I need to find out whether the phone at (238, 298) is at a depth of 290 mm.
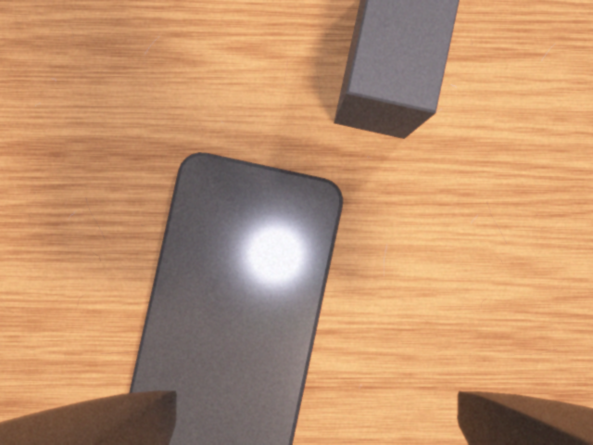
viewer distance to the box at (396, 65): 180 mm.
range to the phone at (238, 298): 219 mm.
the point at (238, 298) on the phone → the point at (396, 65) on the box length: 116 mm.
